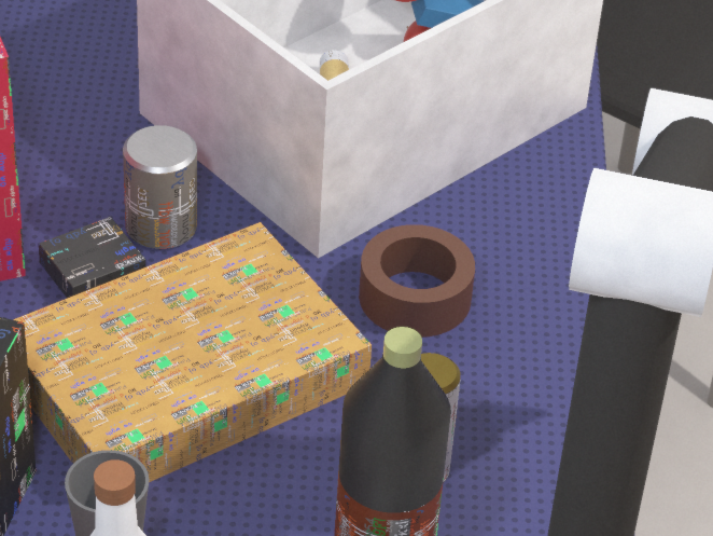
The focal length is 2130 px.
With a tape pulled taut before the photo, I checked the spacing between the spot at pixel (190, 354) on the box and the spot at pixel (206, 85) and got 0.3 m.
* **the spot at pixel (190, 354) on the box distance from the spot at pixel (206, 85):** 0.3 m
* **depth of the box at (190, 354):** 1.8 m
